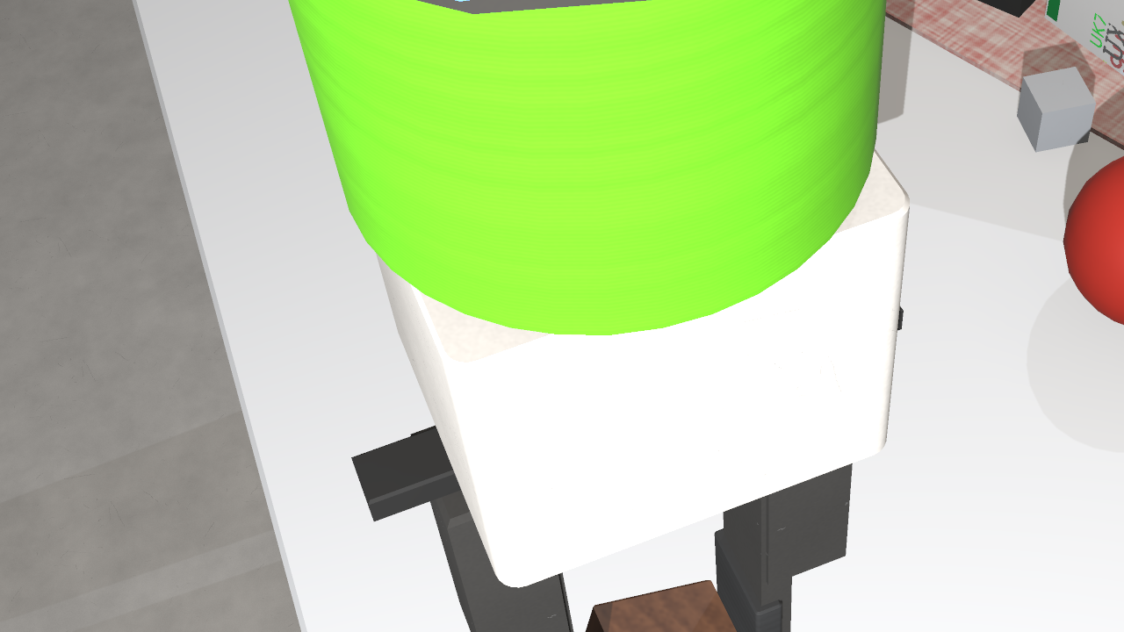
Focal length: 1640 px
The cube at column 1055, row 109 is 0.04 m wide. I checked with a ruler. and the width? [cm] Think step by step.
Real size = 4.0 cm (as stated)
Answer: 4.0 cm
